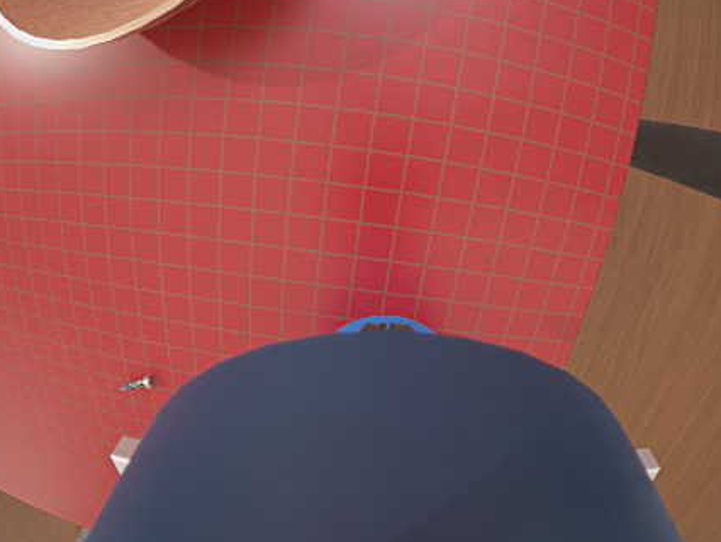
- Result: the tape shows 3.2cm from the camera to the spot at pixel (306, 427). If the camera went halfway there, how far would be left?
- 1.6cm
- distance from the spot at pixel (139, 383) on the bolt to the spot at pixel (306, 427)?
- 22.6cm
